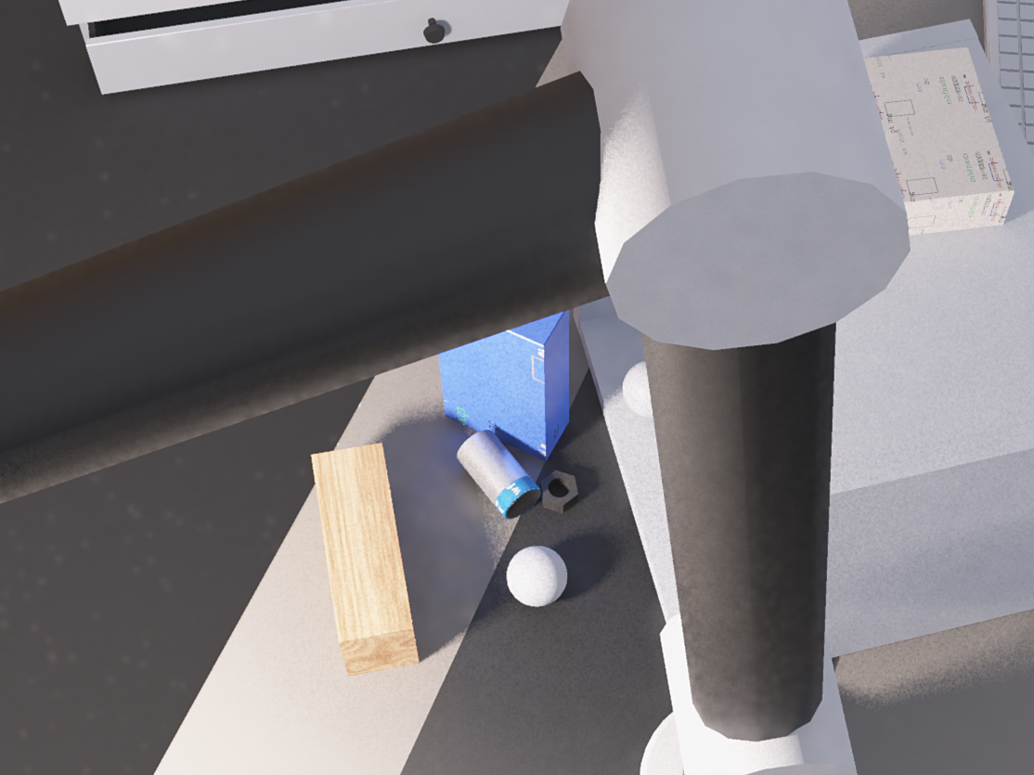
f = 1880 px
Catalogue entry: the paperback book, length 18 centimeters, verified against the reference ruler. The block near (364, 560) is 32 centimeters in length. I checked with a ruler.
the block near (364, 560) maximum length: 32 centimeters
